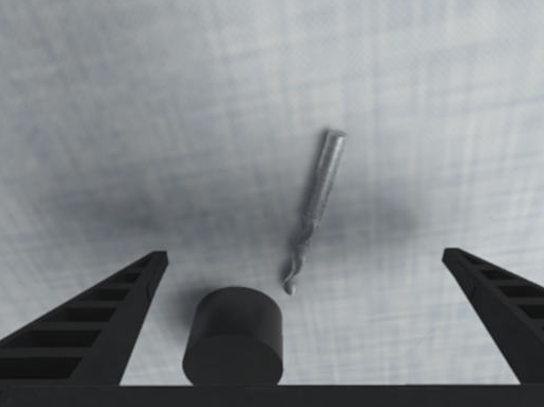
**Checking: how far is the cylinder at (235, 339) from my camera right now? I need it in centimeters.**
~13 cm

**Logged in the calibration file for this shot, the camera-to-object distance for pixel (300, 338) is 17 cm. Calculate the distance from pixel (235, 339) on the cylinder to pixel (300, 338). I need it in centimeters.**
~5 cm

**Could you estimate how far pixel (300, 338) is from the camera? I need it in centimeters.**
17 cm

